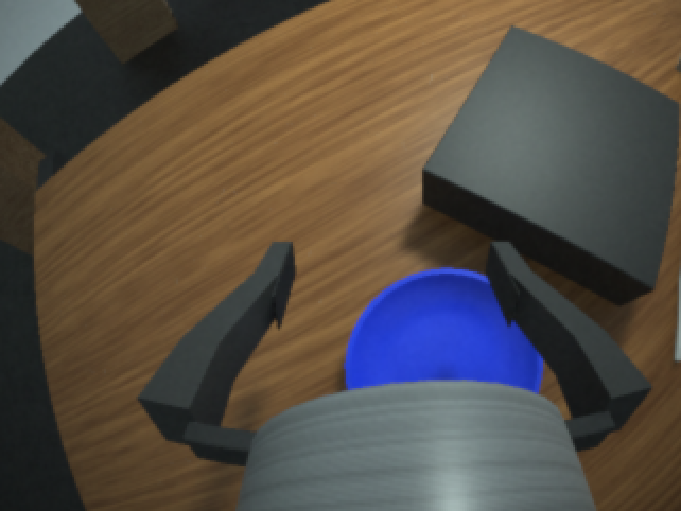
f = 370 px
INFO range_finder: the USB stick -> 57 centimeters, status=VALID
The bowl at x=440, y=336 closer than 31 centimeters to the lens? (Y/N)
Y
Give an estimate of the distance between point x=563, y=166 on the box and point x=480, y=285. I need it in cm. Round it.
That's roughly 8 centimeters.
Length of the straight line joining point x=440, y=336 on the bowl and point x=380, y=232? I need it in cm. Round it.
approx 8 centimeters
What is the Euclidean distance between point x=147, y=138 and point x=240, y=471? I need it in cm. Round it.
They're about 30 centimeters apart.
